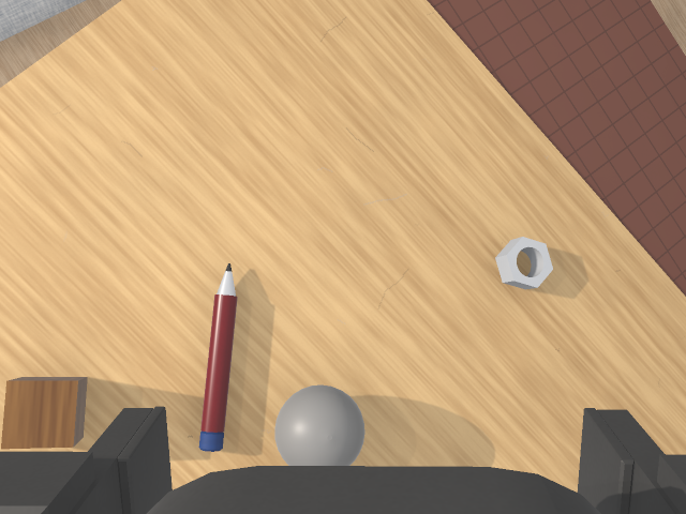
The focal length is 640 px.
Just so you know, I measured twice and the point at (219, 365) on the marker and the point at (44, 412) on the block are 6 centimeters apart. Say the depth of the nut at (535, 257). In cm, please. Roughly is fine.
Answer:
28 centimeters.
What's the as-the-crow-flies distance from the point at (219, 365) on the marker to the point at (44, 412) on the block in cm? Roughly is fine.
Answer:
6 centimeters.
